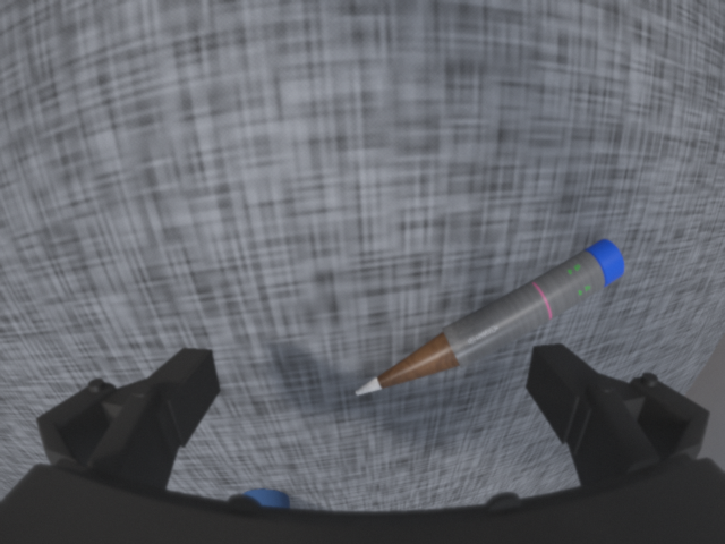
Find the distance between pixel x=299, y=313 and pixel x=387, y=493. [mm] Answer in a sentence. The straight-line distance between pixel x=299, y=313 and pixel x=387, y=493 is 183 mm.
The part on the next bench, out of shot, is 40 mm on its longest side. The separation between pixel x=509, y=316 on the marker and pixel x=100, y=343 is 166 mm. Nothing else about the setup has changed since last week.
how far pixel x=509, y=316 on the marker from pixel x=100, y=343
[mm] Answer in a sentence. The vector from pixel x=509, y=316 on the marker to pixel x=100, y=343 has a length of 166 mm.
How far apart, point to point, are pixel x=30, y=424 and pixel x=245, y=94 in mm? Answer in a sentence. From pixel x=30, y=424 to pixel x=245, y=94 it is 229 mm.
